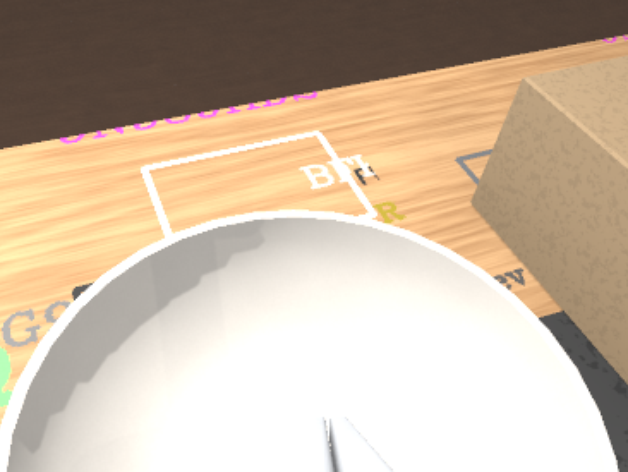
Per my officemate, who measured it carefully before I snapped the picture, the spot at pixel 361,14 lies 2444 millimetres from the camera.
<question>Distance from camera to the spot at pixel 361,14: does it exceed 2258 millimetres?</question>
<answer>Yes.</answer>
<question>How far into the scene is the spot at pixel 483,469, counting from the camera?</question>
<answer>Depth: 155 millimetres.</answer>
